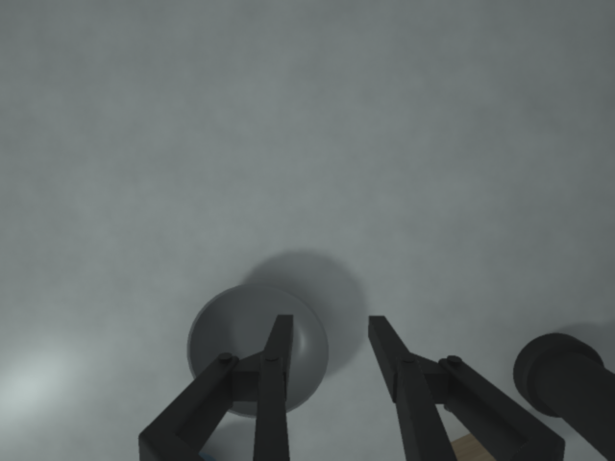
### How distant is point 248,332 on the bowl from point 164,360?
Around 10.1 cm, point to point.

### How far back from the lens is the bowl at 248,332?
38.2 cm or so.

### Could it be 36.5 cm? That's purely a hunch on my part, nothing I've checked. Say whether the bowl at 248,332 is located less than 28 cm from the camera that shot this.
No.

